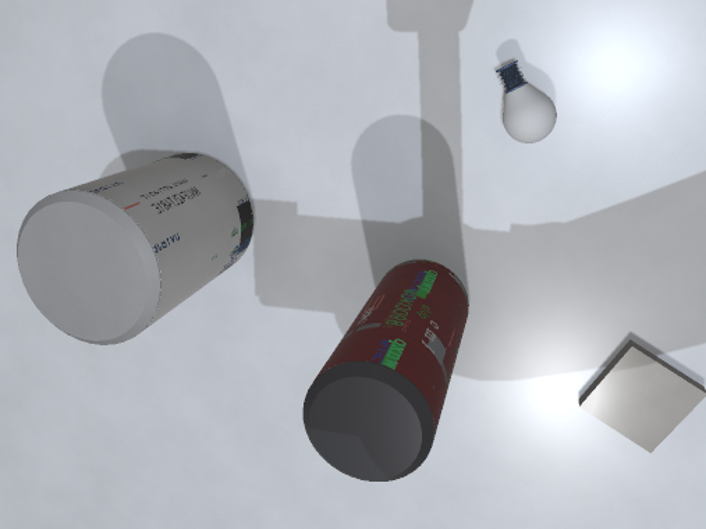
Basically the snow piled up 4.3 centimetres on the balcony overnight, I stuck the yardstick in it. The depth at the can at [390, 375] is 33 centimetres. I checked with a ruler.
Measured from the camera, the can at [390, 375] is 33 centimetres away.
